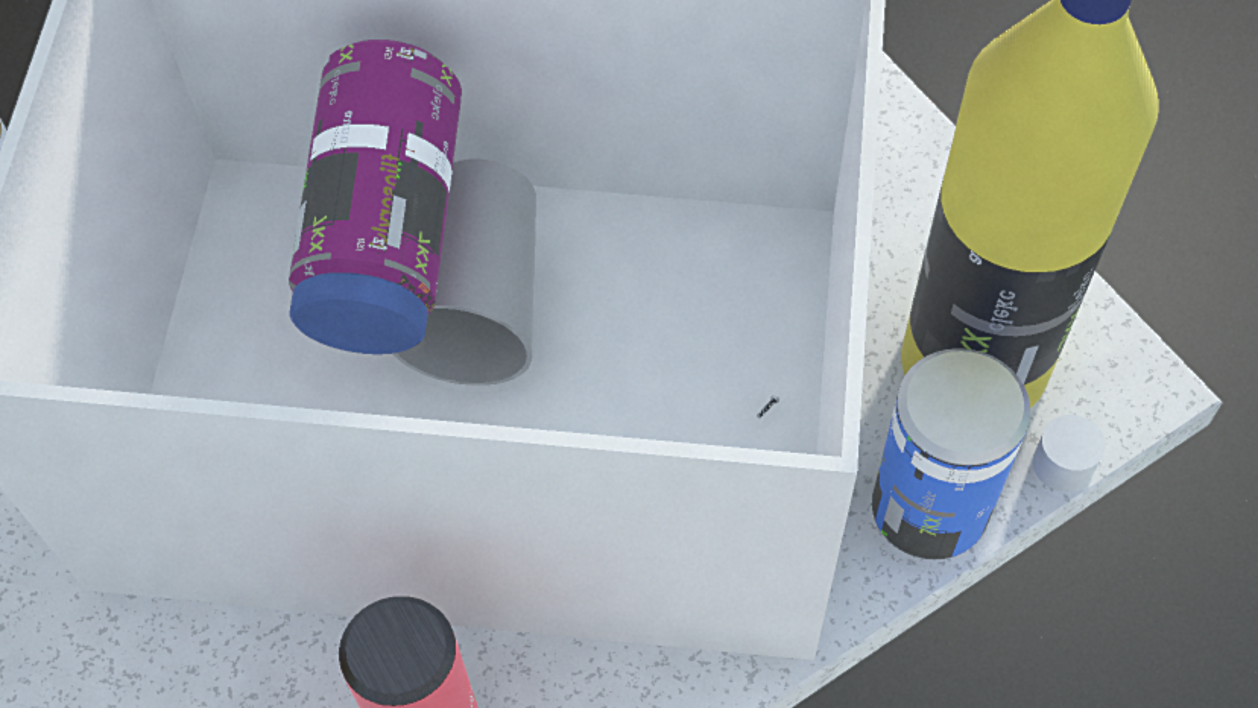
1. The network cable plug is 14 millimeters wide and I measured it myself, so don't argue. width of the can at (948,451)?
approx. 63 millimeters
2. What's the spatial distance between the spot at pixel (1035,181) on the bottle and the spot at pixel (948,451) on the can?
approx. 136 millimeters
